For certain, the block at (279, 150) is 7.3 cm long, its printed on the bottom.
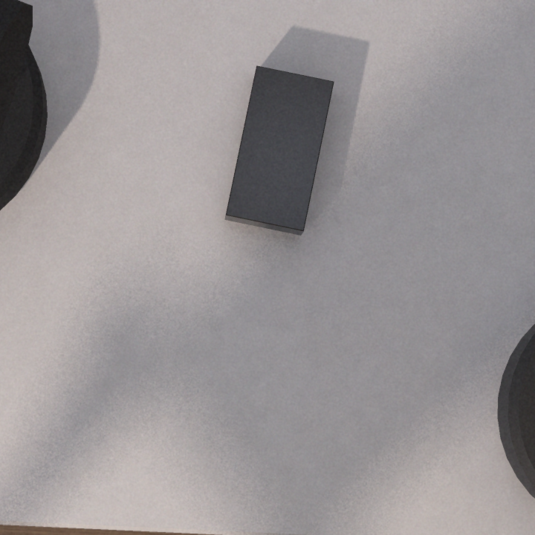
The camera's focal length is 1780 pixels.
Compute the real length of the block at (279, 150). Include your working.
True size = 7.3 cm (from the question)
Answer: 7.3 cm
